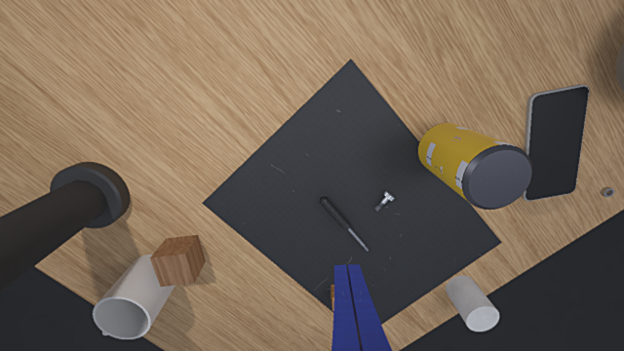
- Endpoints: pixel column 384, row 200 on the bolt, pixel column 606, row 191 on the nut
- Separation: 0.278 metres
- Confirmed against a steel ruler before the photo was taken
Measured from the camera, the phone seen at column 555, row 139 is 0.332 metres away.
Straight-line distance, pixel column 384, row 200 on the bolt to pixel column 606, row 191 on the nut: 0.278 metres.
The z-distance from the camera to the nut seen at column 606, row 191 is 0.358 metres.
